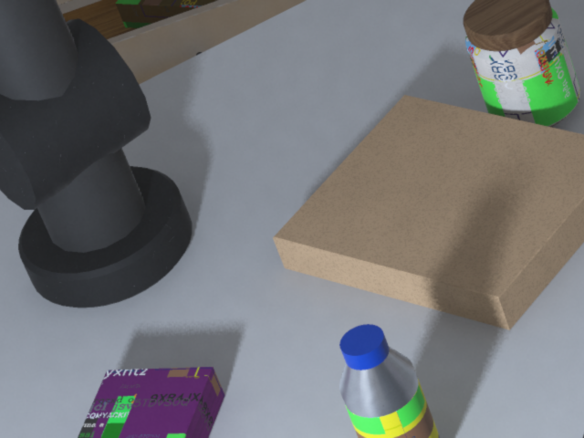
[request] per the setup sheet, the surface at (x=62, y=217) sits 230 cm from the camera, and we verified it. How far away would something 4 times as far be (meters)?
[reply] 9.2
